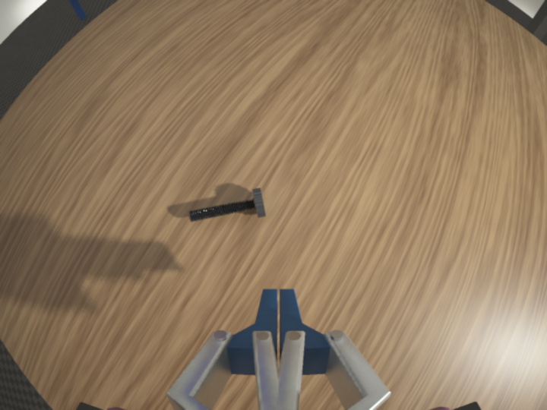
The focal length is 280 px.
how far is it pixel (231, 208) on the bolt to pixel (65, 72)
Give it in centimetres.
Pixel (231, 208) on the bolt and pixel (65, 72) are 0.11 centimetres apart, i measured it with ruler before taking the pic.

It looks closer to 30 centimetres, so I'd double-check that 0.11 centimetres.

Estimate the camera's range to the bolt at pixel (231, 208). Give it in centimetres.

The depth is 17.8 centimetres.

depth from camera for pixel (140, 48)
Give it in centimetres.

Estimated at 25.3 centimetres.

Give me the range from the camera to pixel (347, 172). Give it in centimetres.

Looks like 19.8 centimetres.

